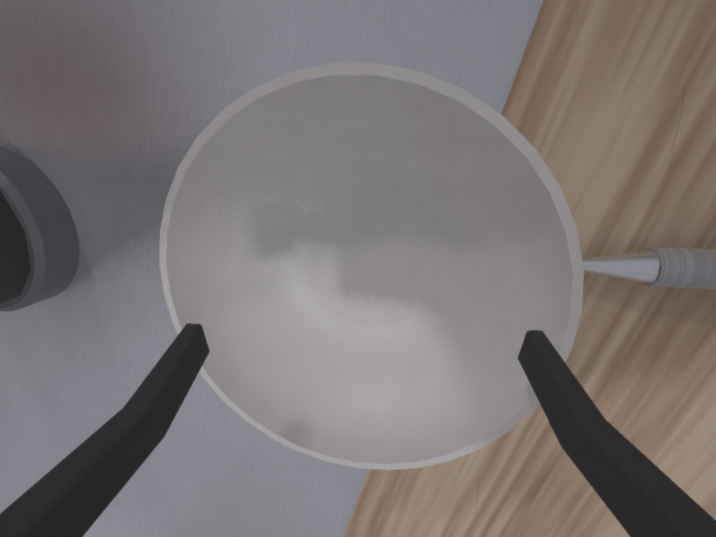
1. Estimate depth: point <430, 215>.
around 14.7 cm
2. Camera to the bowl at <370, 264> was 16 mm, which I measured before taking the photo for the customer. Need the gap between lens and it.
I think there's been a mix-up: it looks like 16 cm, not 16 mm.
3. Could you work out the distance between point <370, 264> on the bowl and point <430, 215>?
around 3.4 cm
